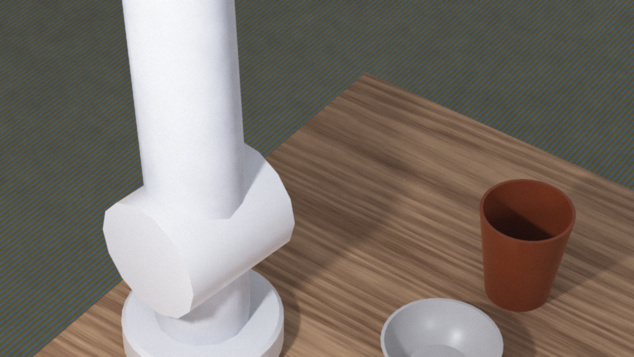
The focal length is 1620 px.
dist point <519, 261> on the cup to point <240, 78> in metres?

1.839

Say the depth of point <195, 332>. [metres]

1.37

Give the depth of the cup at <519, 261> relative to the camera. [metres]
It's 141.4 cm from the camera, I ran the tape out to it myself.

1.414

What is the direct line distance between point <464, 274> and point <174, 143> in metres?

0.376

